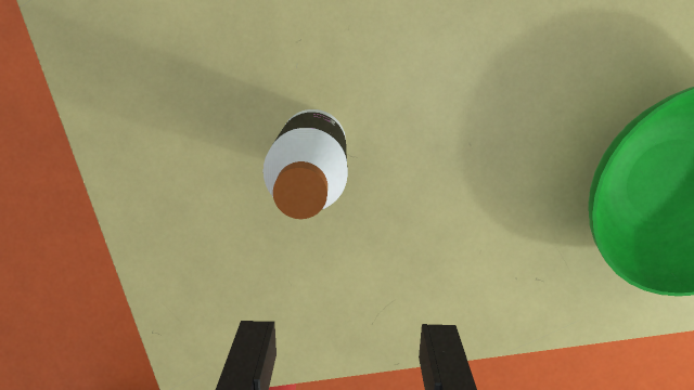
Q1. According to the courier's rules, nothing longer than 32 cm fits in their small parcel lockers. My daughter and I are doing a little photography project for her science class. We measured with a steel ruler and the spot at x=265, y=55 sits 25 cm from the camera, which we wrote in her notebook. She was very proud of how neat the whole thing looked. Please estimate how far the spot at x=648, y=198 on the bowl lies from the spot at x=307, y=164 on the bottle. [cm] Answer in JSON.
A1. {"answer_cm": 23}

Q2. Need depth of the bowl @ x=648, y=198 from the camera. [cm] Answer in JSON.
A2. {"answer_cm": 28}

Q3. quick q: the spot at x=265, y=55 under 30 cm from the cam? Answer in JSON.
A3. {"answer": true}

